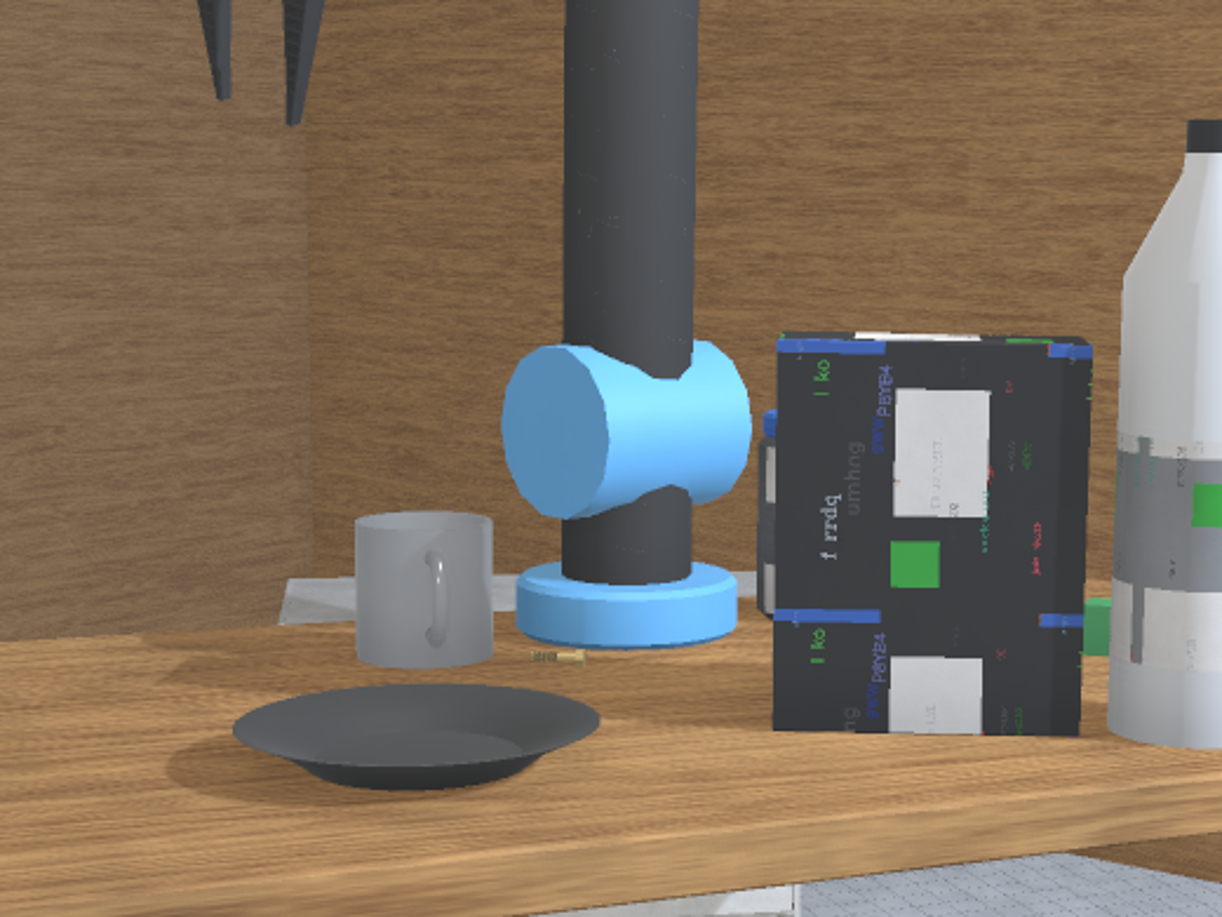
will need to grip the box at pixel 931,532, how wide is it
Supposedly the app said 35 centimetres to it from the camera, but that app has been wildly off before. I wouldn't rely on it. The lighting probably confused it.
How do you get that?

Depth ≈ 118.0 cm
Edges: (776, 531), (1083, 537)
Size in the image = √((1083 - 776)² + (537 - 531)²) = 307 px
Focal length ≈ 2350 px
Physical size = depth × size in the image / focal length = 118.0 × 307 / 2350 = 15.4 cm
